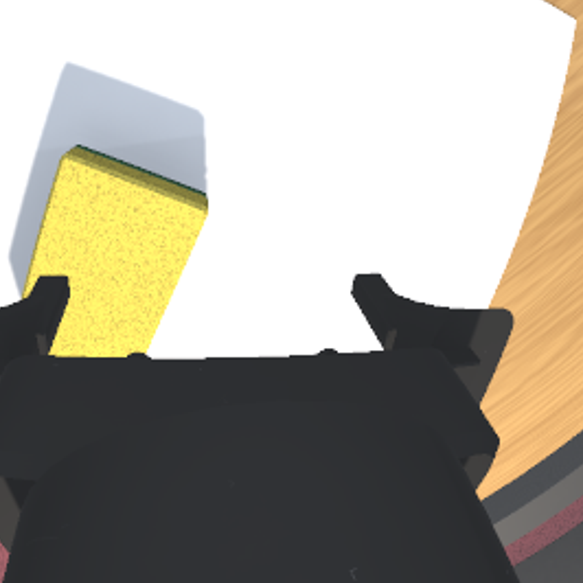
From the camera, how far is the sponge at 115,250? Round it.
21 centimetres
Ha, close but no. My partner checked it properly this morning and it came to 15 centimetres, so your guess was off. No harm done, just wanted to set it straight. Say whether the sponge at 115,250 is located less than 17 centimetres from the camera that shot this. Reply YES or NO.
YES
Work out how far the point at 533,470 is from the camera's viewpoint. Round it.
86 centimetres
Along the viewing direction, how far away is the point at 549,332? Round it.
23 centimetres
